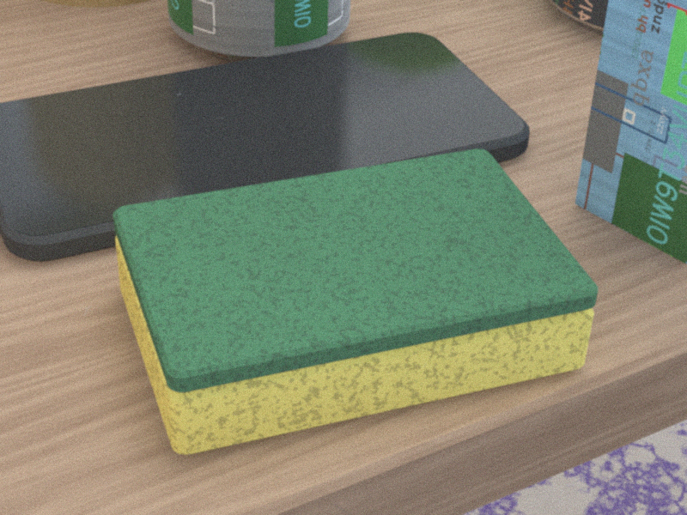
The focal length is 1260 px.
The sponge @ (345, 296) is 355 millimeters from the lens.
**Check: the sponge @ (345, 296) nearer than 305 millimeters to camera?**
no

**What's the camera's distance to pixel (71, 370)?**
approximately 374 millimeters

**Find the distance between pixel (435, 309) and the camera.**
approximately 352 millimeters

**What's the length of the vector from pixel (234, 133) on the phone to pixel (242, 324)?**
approximately 138 millimeters

